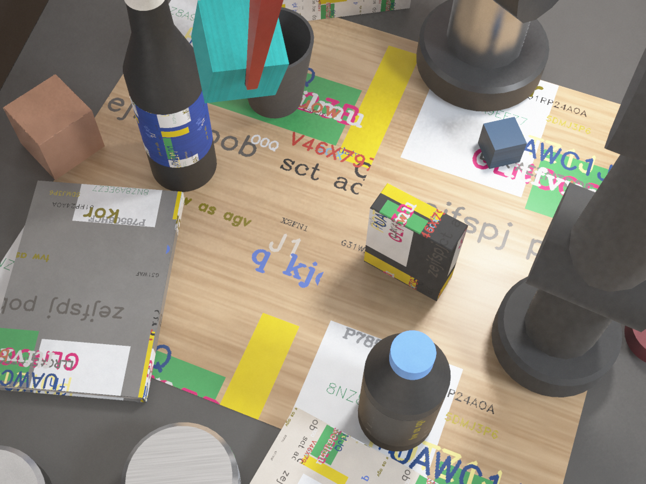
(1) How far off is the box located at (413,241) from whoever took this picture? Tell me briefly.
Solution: 67.8 cm from the camera.
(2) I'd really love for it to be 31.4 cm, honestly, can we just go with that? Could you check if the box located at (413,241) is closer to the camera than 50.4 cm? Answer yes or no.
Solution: No
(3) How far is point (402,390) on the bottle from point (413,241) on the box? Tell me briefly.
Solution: About 13.8 cm, straight-line.
